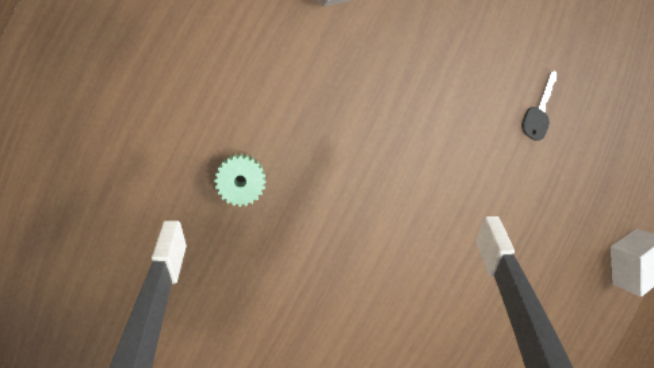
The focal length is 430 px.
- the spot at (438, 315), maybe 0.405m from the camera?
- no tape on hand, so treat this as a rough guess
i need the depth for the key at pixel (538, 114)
0.284m.

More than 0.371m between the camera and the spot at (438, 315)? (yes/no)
No.

